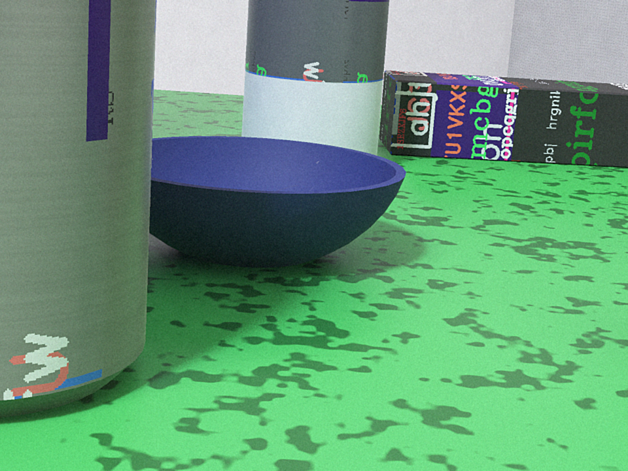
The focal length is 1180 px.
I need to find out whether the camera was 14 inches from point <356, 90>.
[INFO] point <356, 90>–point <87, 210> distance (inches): 11
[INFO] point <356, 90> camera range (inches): 19
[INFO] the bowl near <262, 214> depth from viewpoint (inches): 13
